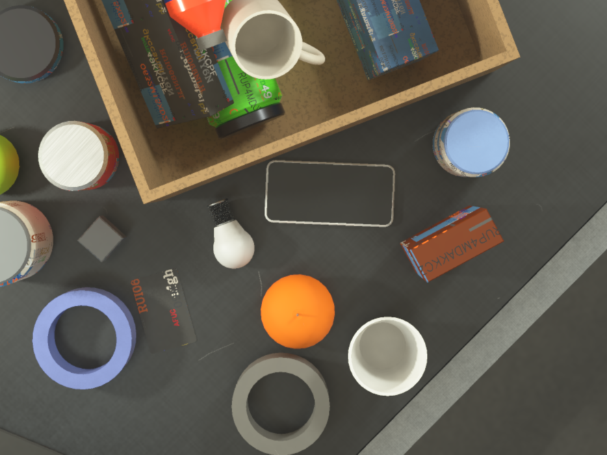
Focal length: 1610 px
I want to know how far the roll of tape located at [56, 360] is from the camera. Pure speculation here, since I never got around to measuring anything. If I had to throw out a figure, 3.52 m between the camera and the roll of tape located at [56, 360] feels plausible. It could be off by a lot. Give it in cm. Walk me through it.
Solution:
Actual size ≈ 11.4 cm
Endpoints: (47, 374), (120, 300)
Size in the image = √((120 − 47)² + (374 − 300)²) = 104 px
Distance from the camera = focal length × actual size / size in the image = 1610 × 11.4 / 104 = 176.5 cm
